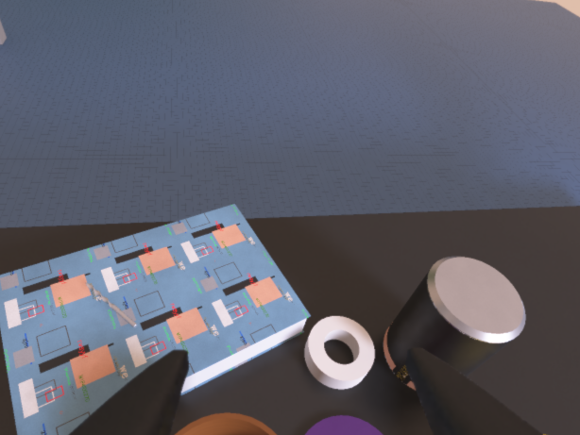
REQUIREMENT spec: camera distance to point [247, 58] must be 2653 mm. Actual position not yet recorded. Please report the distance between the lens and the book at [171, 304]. The camera is 330 mm from the book at [171, 304].
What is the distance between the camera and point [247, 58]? 2582 mm.
